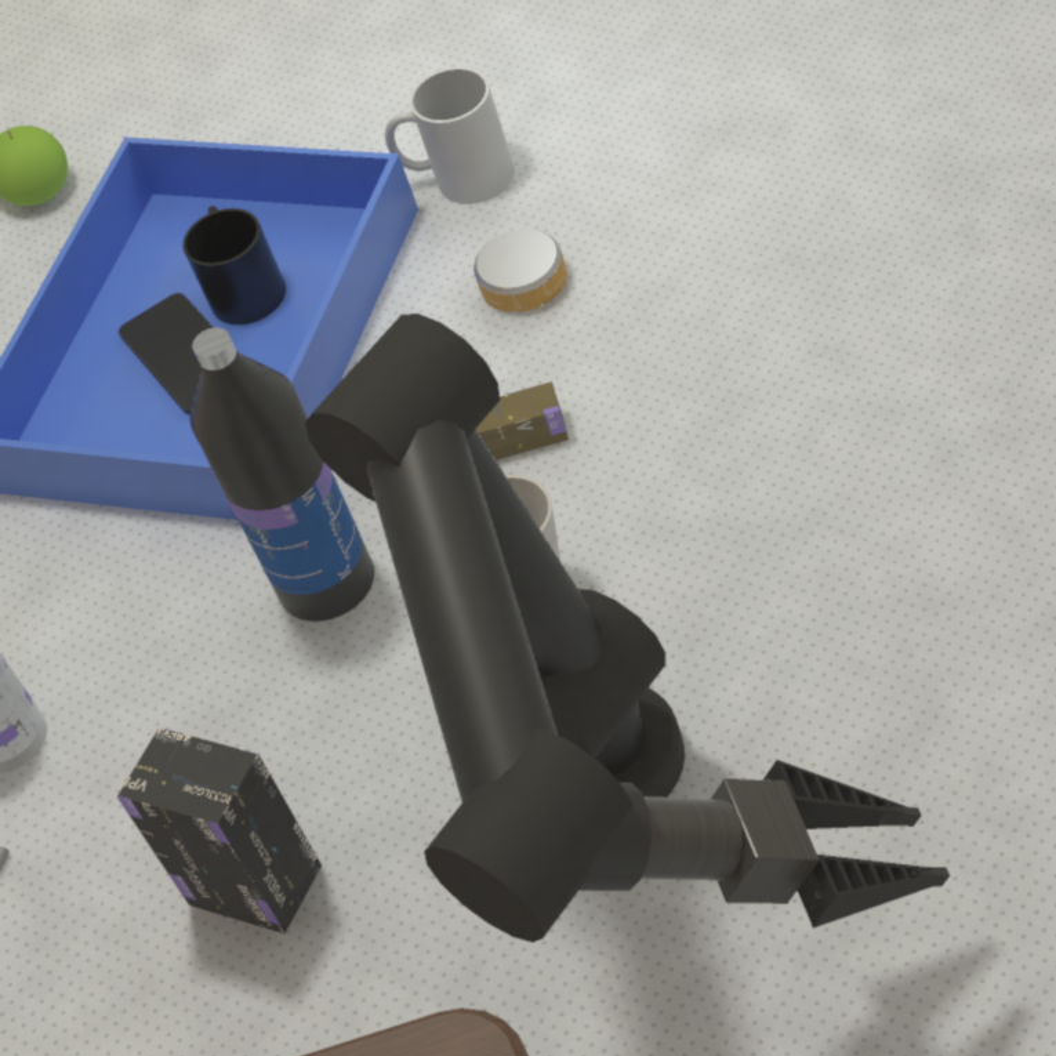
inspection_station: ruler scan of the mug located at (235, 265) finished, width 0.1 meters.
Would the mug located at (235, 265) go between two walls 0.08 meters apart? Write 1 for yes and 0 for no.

0

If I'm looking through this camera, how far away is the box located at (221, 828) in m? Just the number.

2.43

